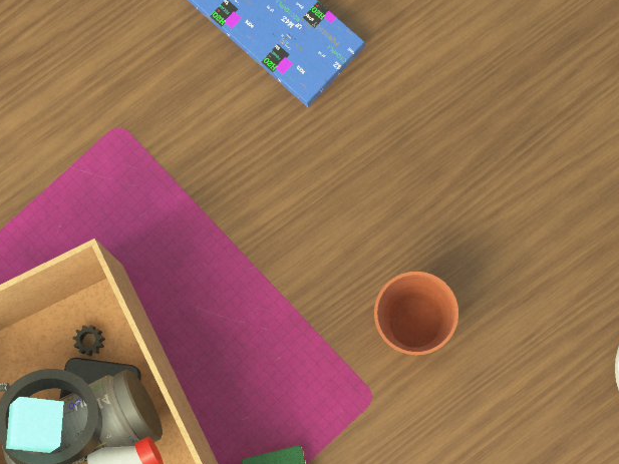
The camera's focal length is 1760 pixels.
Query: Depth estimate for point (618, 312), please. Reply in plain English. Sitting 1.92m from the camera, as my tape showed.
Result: 1.92m from the camera.
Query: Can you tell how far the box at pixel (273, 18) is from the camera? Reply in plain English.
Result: That's 1.97m.
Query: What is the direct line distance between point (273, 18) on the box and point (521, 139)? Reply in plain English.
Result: It comes to 0.31m.
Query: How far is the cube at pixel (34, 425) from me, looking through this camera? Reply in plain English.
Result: The depth is 1.74m.
